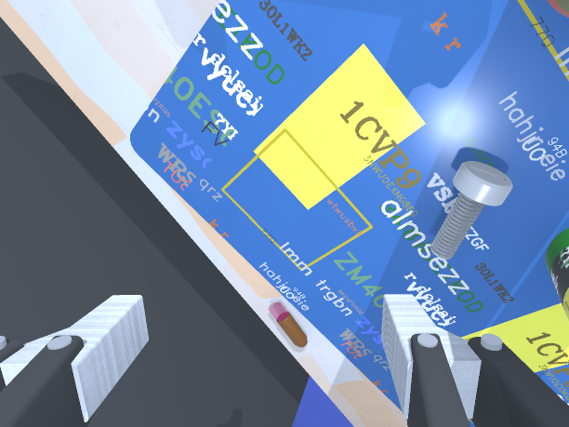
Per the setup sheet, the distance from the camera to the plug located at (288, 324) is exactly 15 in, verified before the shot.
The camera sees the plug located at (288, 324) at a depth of 15 in.
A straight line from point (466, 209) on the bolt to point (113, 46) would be 11.9 in long.
